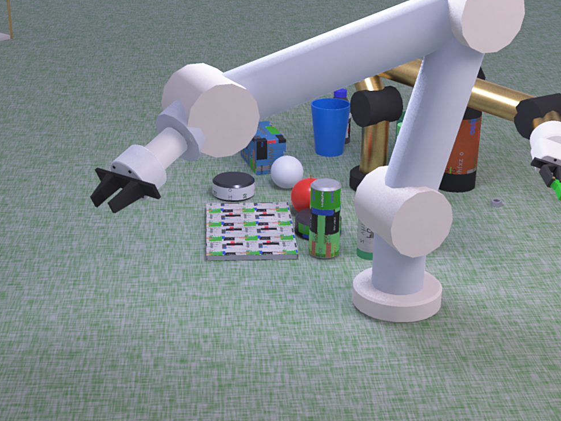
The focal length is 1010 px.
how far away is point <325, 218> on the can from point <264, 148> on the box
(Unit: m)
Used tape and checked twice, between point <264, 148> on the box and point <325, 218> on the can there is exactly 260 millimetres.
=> 0.26 m
